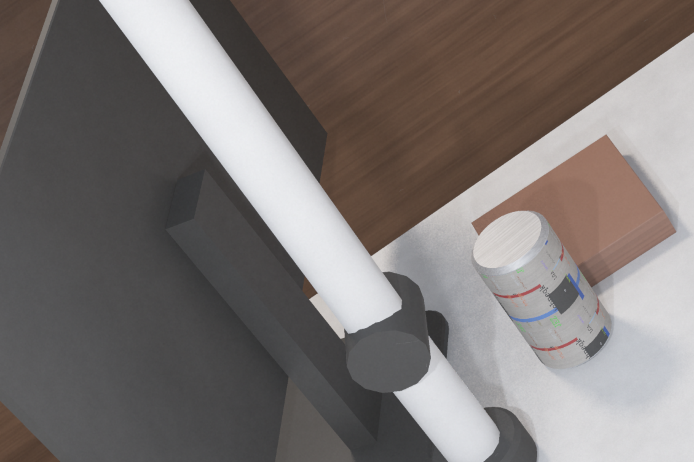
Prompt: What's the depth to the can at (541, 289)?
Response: It's 1.46 meters away.

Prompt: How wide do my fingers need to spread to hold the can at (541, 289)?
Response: Something like 0.07 meters.

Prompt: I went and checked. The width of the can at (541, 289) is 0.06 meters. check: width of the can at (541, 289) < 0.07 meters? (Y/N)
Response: Y

